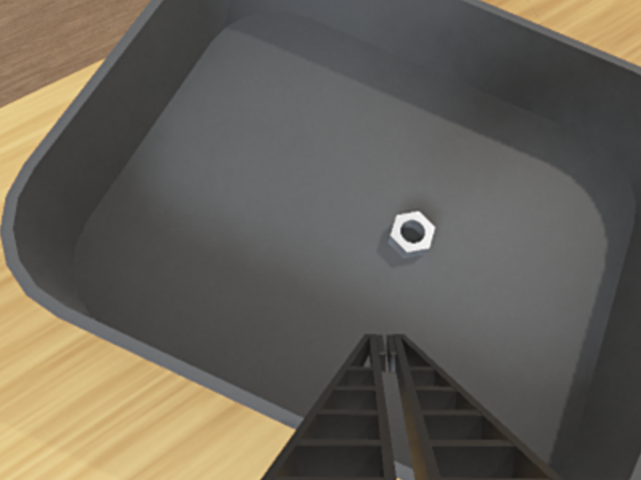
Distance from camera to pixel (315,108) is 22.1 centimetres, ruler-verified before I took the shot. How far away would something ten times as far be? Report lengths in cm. 221 centimetres
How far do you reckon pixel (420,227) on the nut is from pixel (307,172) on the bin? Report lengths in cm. 5.1 centimetres
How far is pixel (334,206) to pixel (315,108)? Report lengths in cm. 4.6 centimetres
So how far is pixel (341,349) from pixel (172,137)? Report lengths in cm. 10.9 centimetres
